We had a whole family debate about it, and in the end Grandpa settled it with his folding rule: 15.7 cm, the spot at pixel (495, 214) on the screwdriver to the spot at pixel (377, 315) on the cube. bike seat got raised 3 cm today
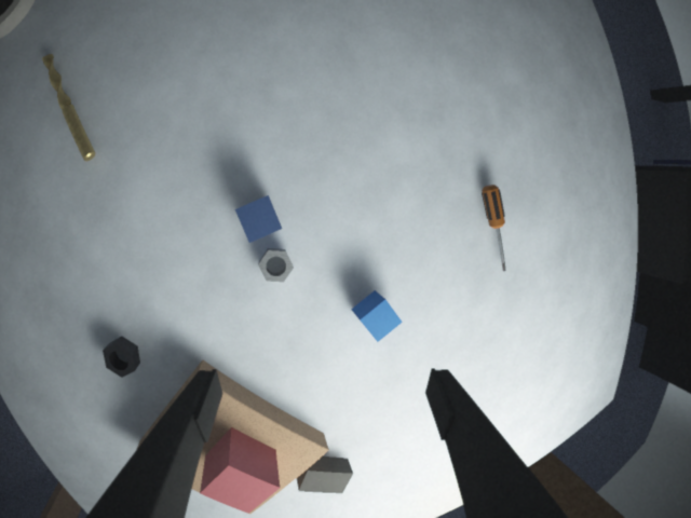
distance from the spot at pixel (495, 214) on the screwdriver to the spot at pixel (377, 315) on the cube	15.7 cm
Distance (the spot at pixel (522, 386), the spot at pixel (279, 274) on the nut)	37 cm
